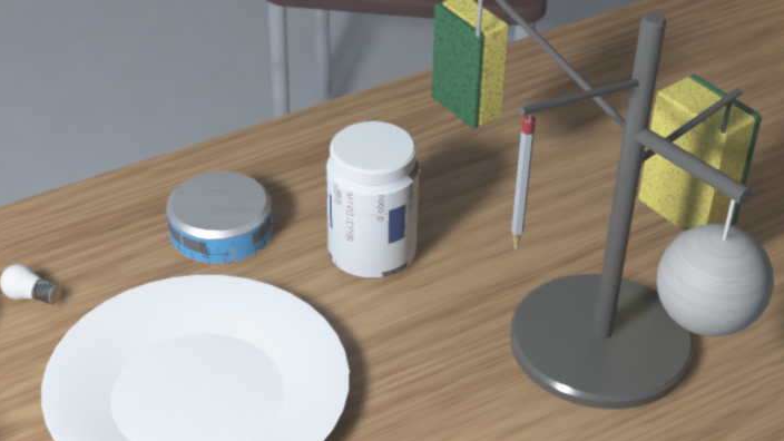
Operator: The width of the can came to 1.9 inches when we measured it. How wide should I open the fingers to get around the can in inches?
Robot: 1.9 inches
